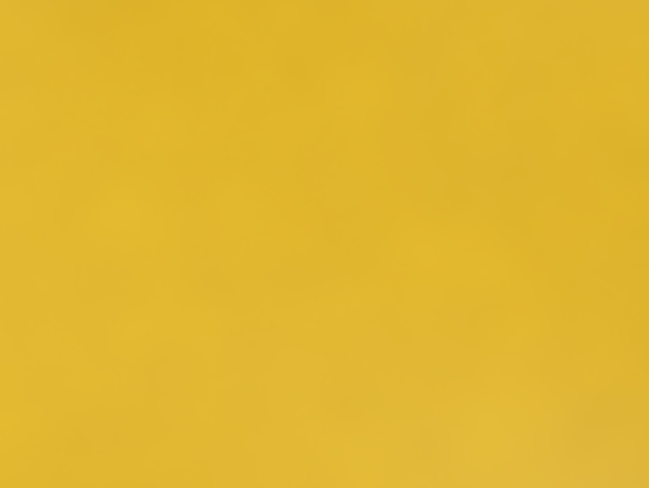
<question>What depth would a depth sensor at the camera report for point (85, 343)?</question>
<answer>Maybe 214 millimeters.</answer>
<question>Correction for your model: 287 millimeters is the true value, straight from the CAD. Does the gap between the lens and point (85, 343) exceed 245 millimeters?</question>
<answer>yes</answer>
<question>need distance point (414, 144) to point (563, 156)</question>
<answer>I get 33 millimeters.</answer>
